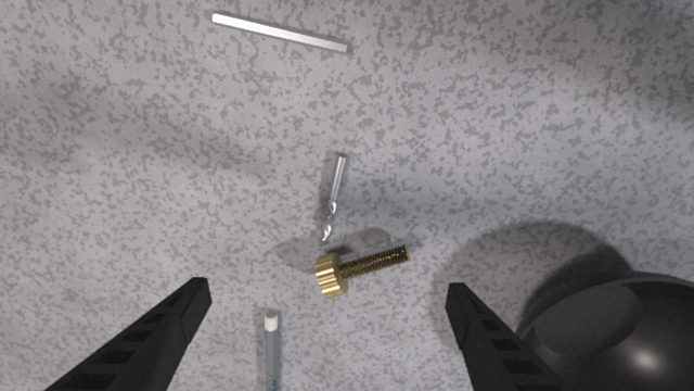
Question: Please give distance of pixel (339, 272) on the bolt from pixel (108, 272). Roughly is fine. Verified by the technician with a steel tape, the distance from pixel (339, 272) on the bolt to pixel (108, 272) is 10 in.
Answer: Straight line: 10 in.

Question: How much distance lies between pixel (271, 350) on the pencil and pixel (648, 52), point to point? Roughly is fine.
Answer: 17 in

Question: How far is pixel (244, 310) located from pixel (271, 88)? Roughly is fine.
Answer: 9 in

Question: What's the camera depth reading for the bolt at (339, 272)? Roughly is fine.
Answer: 12 in from the camera.

